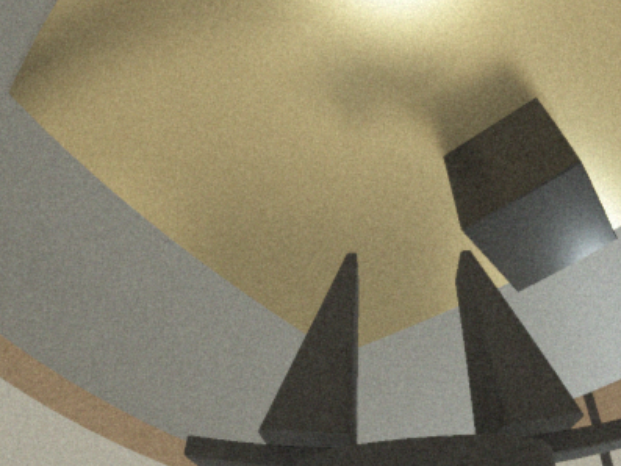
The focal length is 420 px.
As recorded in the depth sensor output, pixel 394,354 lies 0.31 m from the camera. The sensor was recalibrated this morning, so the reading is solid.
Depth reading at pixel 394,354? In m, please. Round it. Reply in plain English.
The answer is 0.31 m.
